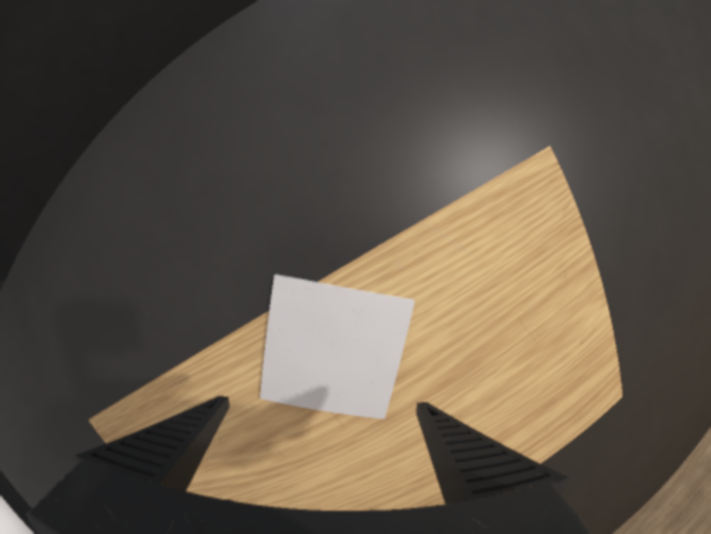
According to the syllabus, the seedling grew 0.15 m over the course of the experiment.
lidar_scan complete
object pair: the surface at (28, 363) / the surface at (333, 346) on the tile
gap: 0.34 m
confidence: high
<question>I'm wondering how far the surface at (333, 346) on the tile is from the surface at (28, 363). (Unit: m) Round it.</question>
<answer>Straight line: 0.34 m.</answer>
